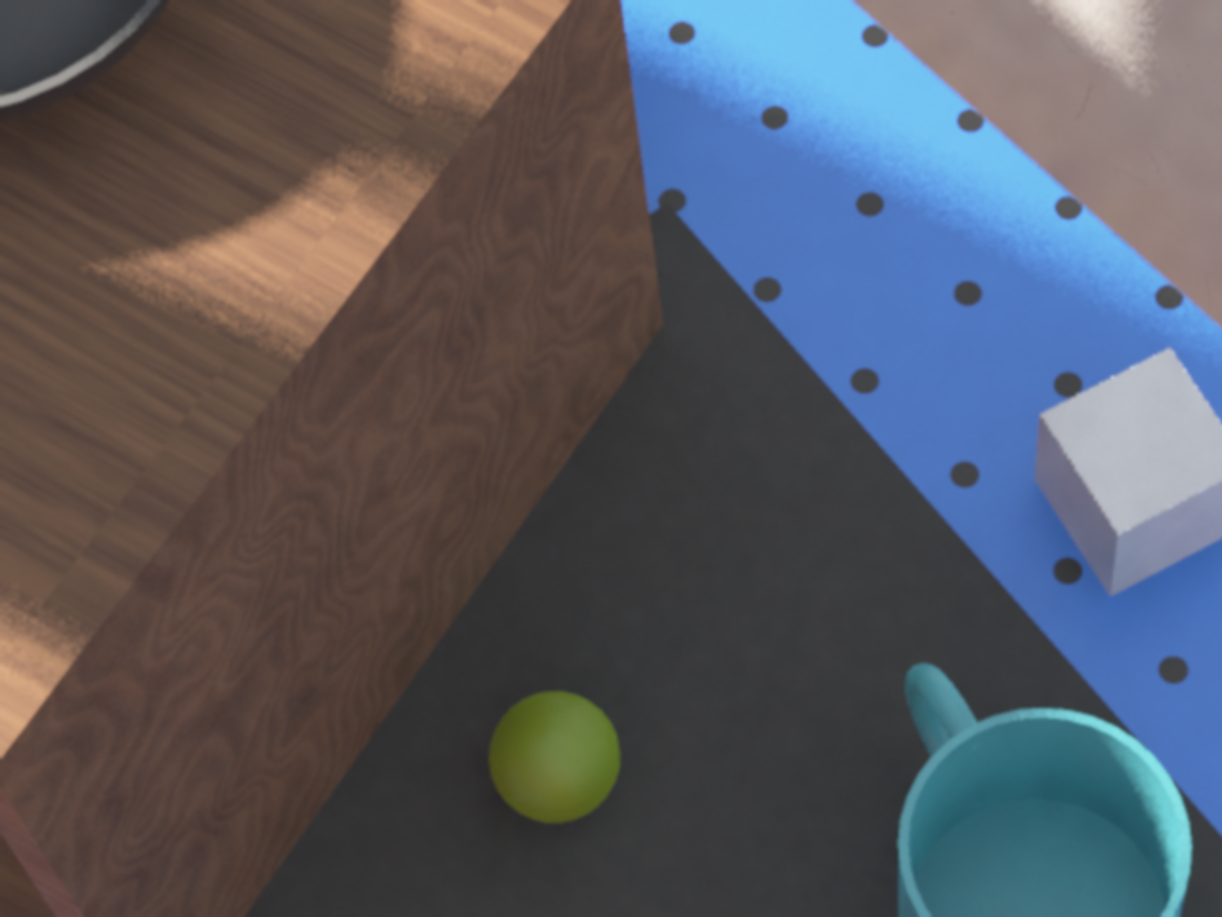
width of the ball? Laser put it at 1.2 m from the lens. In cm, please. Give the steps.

Distance = 120.0 cm (from the question)
Edges: (496, 728), (612, 786)
Size in pixels = √((612 - 496)² + (786 - 728)²) = 130 px
Focal length ≈ 3580 px
Actual size = distance · size in pixels / focal length = 120.0 · 130 / 3580 = 4.4 cm
